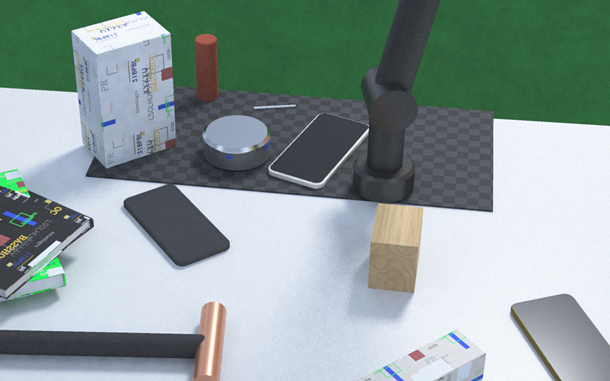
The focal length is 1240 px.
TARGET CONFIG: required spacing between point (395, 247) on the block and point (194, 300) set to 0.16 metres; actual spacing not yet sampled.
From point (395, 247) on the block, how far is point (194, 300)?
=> about 0.22 metres
